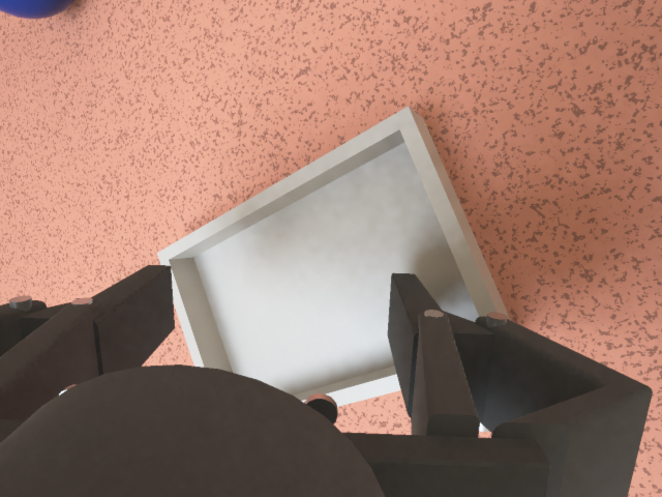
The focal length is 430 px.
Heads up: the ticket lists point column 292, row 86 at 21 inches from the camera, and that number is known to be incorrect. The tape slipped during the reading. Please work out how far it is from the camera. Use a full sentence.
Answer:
The distance between the lens and point column 292, row 86 is 7 inches.
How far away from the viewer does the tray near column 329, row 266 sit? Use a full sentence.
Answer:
The z-distance from the camera to the tray near column 329, row 266 is 6.7 inches.
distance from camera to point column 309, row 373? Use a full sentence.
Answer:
The camera is separated from point column 309, row 373 by 7 inches.
